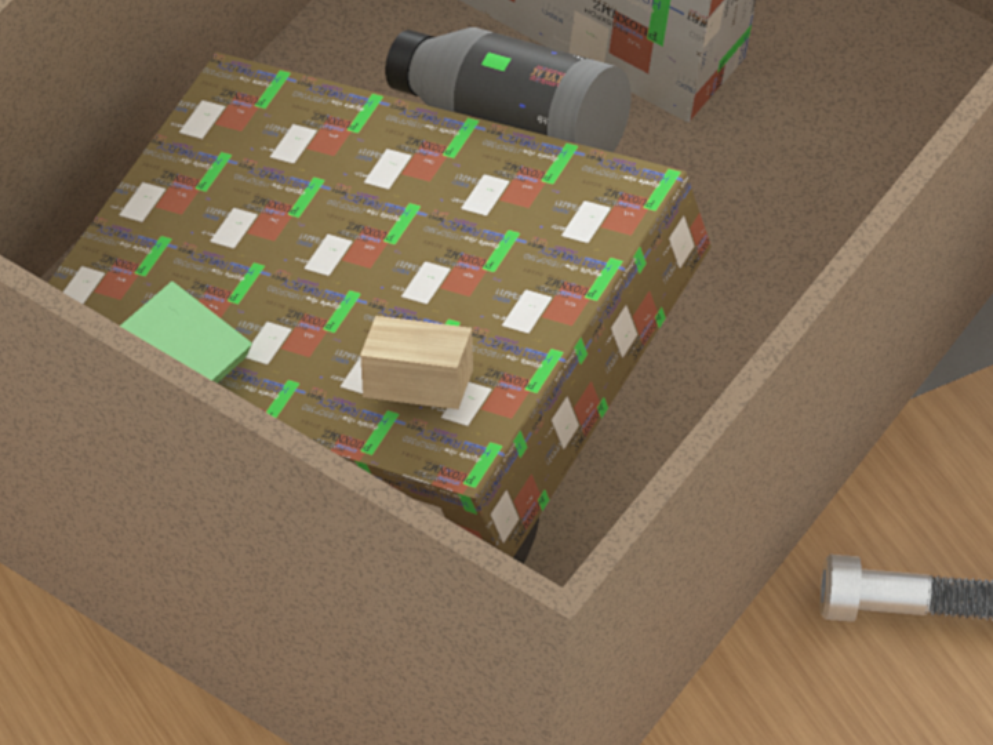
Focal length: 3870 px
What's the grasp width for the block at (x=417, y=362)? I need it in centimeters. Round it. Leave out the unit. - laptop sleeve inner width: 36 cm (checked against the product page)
5
